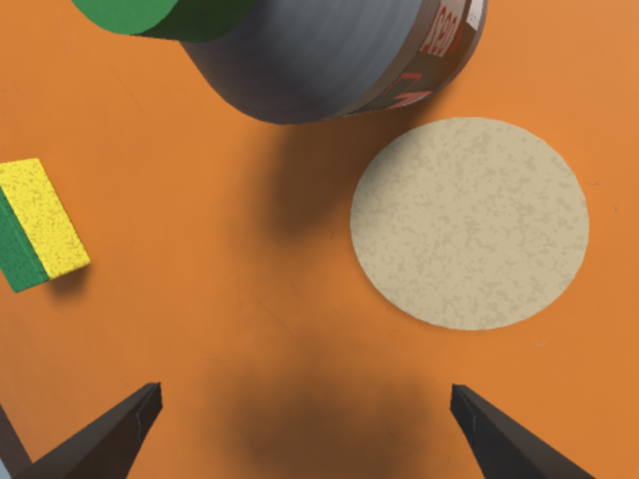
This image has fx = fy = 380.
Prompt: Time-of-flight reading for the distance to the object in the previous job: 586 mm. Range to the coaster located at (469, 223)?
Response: Relative to the camera, the coaster located at (469, 223) sits at a depth of 153 mm.

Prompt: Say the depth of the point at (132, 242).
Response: Relative to the camera, the point at (132, 242) sits at a depth of 265 mm.

